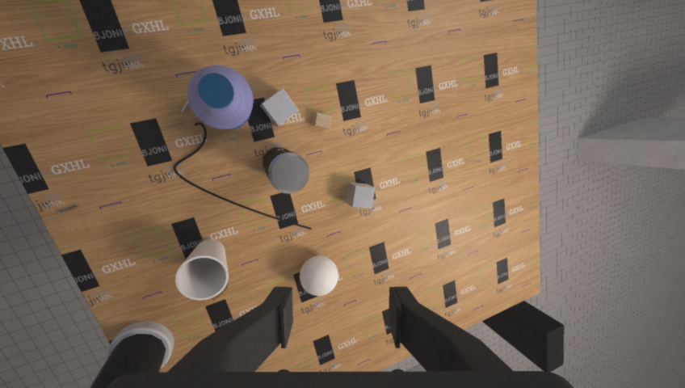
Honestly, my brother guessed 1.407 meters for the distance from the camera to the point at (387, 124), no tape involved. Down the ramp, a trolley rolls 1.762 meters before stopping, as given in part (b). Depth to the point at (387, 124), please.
0.534 meters.
